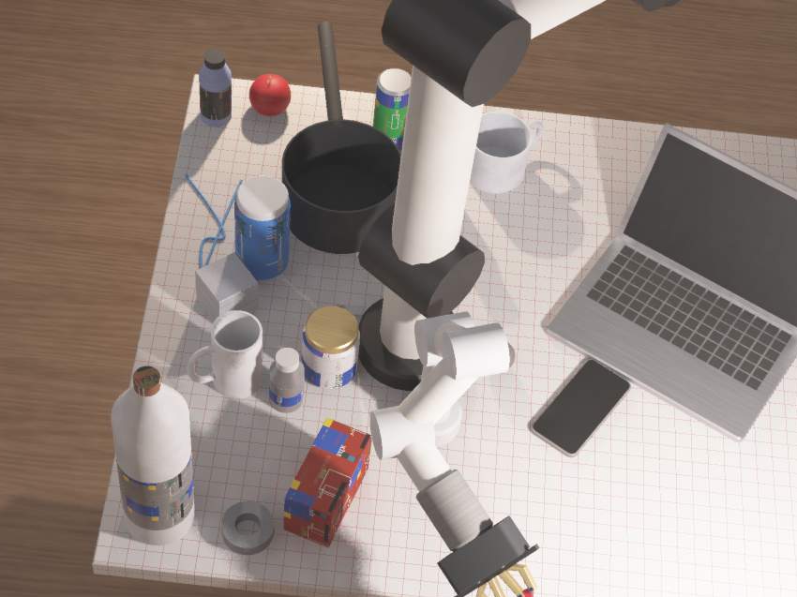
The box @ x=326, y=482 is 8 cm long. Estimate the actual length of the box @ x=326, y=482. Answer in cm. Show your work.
True span: about 8.0 cm (as stated)
Answer: 8.0 cm
